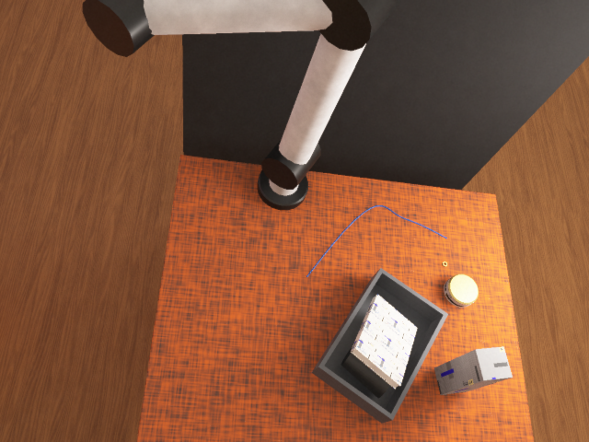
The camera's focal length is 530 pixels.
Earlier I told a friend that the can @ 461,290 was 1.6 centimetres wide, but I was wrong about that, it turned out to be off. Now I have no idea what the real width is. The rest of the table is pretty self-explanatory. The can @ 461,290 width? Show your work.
Distance ~ 139.6 cm
Edge pixels: (446, 298), (475, 283)
Size in the image = sqrt((475 - 446)**2 + (298 - 283)**2) = 33 px
Actual size = distance * size in the image / focal length = 139.6 * 33 / 530 = 8.7 cm
